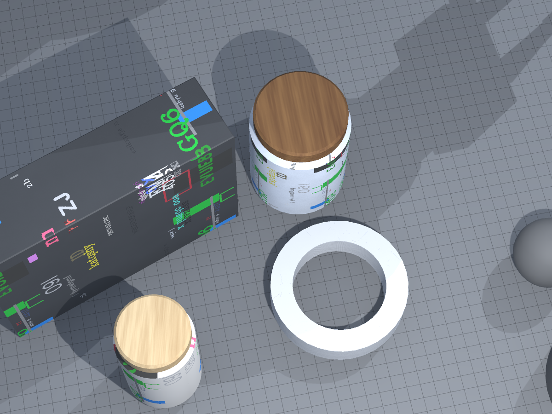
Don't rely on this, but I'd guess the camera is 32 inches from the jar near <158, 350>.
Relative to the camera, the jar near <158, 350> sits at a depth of 34 inches.
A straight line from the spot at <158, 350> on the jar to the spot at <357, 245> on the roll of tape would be 8 inches long.
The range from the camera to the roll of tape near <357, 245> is 39 inches.
